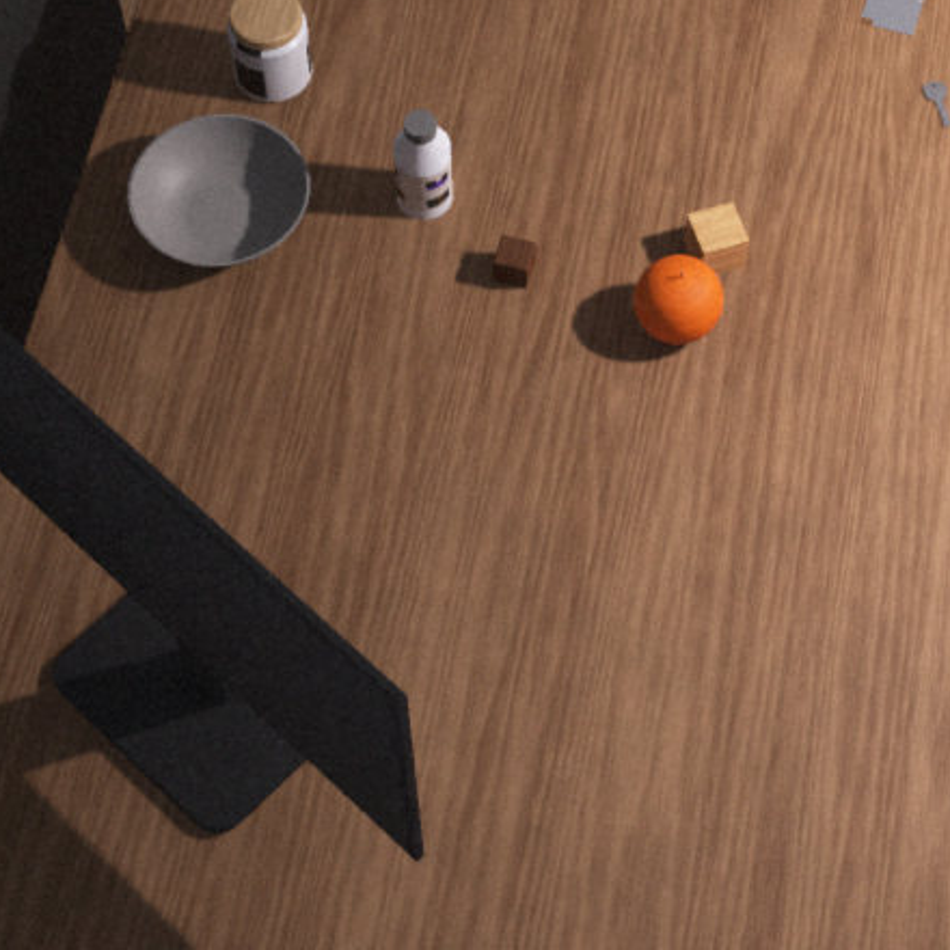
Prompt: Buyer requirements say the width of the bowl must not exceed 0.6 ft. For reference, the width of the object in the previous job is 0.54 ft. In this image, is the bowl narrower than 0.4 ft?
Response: No.

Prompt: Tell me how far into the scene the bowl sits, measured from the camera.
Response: Approximately 7.5 ft.

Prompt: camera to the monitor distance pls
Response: Approximately 5.9 ft.

